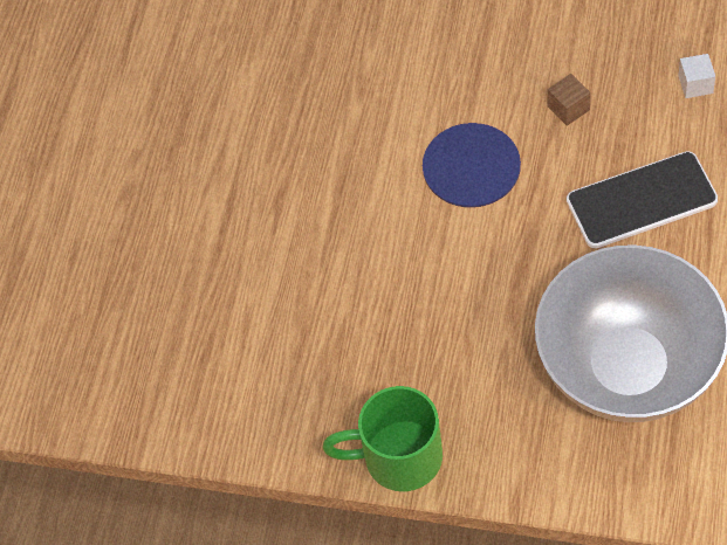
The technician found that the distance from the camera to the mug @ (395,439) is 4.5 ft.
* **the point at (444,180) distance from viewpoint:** 4.9 ft
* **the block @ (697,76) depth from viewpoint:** 4.9 ft
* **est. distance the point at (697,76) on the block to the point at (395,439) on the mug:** 1.3 ft
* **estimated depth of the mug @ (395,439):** 4.5 ft
